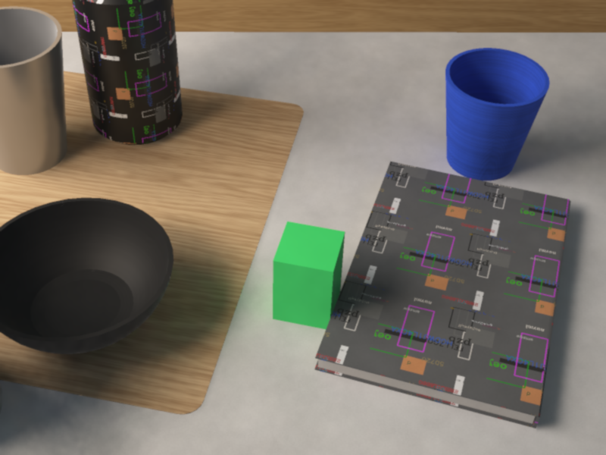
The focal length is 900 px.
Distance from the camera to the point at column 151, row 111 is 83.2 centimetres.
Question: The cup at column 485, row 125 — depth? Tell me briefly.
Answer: 78.1 centimetres from the camera.

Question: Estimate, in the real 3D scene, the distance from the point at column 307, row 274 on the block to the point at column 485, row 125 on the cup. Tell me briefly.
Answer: I get 23.1 centimetres.

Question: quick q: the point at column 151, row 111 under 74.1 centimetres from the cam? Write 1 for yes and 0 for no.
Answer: 0

